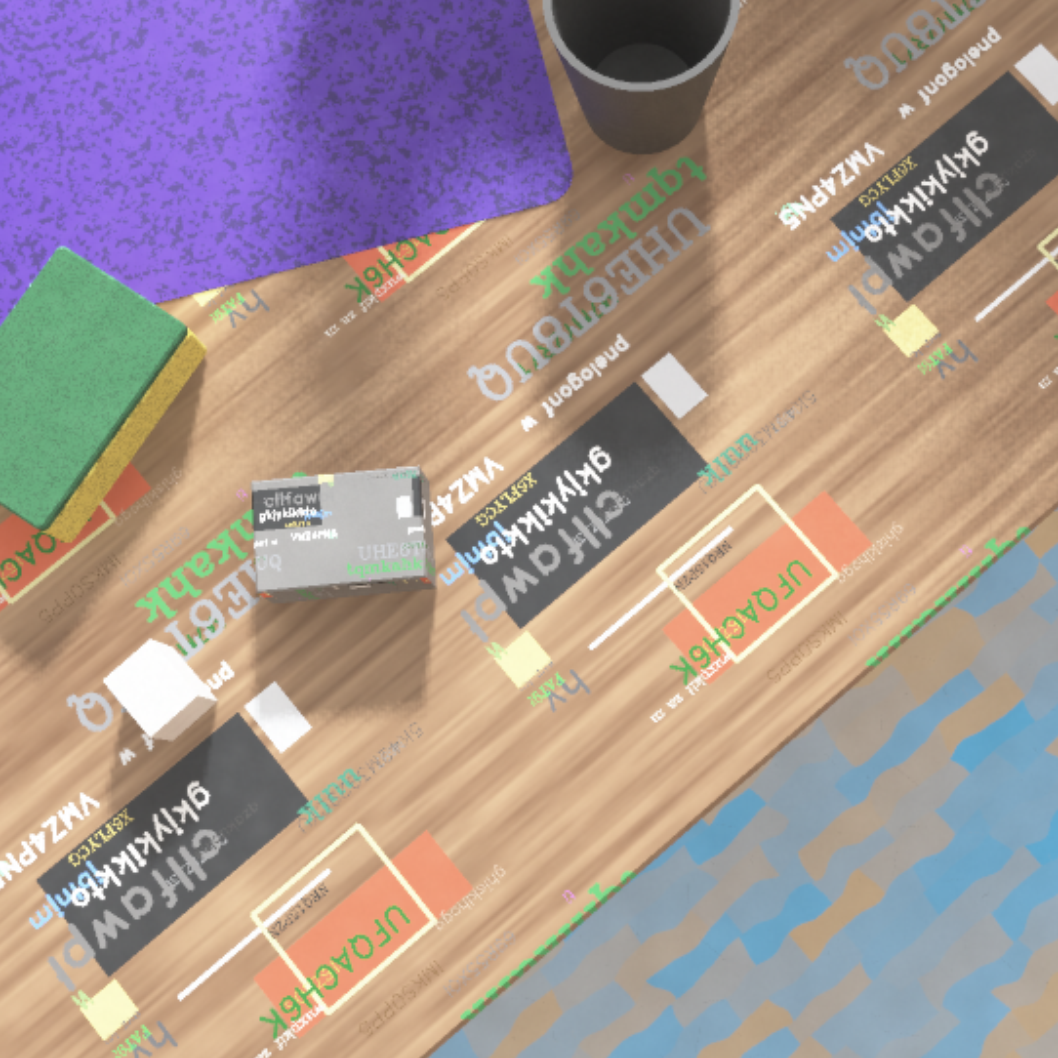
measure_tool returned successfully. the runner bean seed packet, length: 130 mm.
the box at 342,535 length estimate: 65 mm
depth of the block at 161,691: 640 mm
